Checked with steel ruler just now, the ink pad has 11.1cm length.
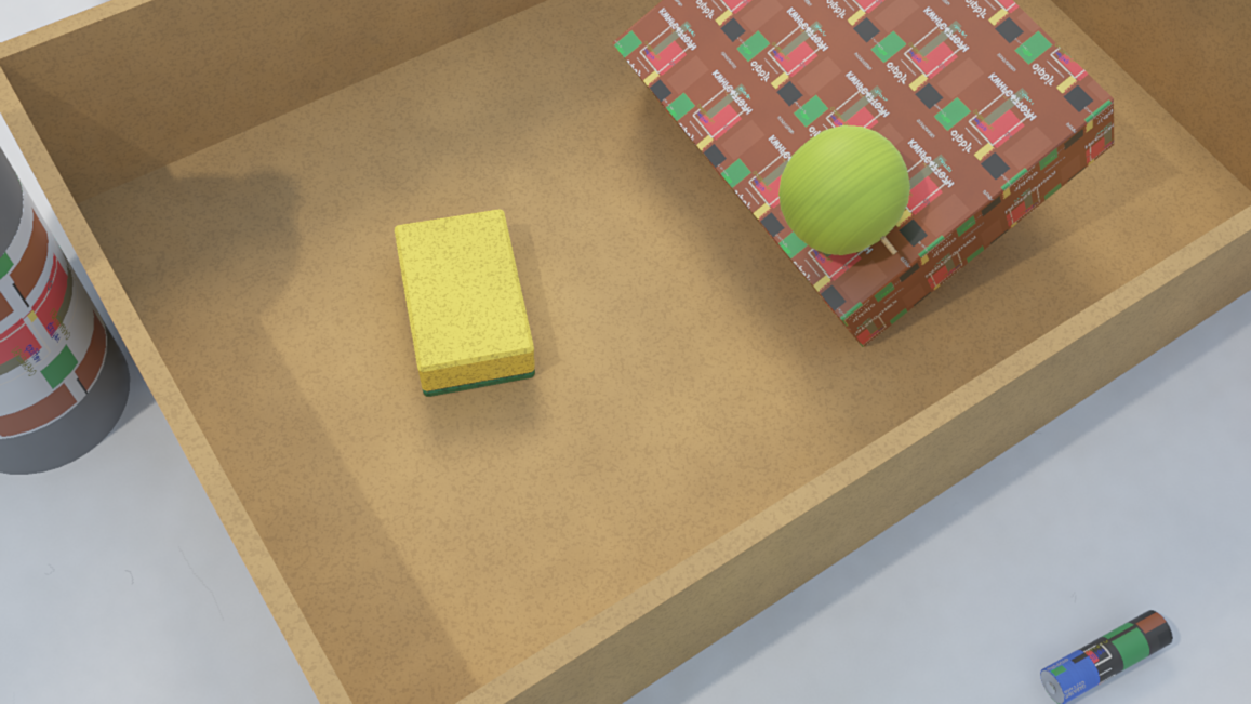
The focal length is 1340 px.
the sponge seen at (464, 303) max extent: 9.3cm
